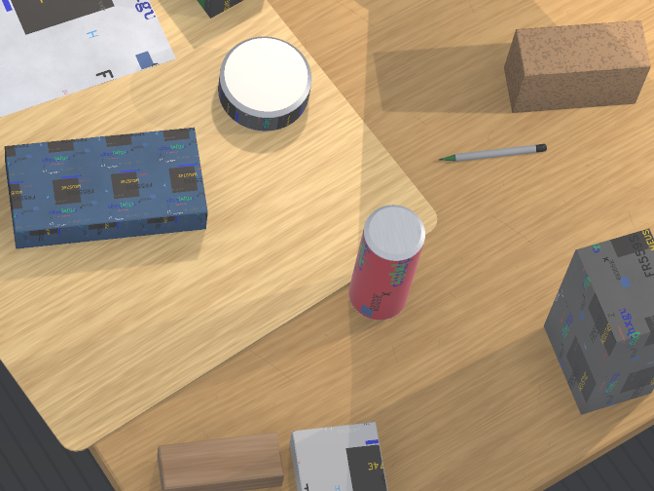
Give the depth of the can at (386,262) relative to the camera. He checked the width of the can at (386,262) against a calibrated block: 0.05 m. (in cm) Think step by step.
Real size ≈ 5.0 cm (from the question)
Edges: (357, 254), (415, 270)
Size in the image = sqrt((415 - 357)^2 + (270 - 254)^2) = 60 px
Focal length ≈ 2630 px
Distance from the camera = focal length * real size / size in the image = 2630 * 5.0 / 60 = 219.2 cm
